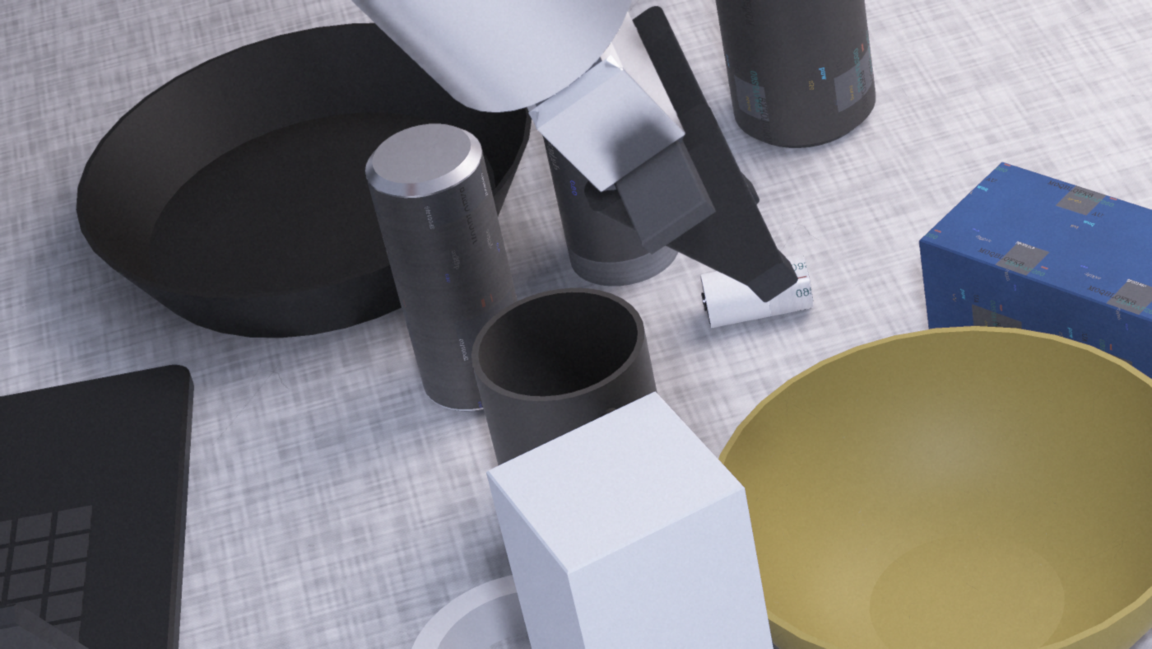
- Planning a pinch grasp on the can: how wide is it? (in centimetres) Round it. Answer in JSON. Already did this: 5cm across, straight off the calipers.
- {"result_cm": 5}
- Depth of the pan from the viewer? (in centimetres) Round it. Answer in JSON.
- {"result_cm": 135}
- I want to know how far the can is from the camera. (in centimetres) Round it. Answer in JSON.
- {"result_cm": 113}
